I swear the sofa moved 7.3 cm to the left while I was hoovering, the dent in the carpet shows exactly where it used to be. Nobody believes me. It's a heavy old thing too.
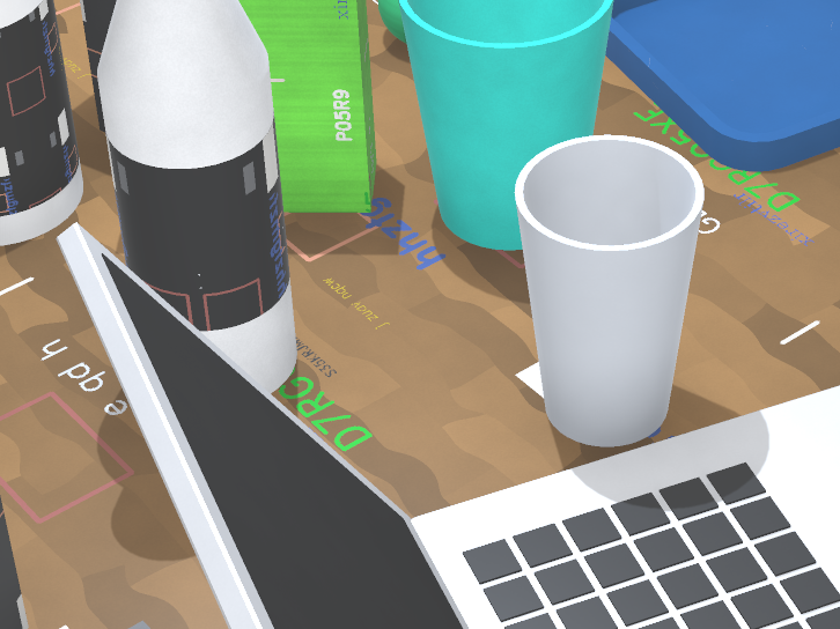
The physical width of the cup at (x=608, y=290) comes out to 6 cm.
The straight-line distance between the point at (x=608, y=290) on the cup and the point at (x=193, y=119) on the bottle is 15 cm.
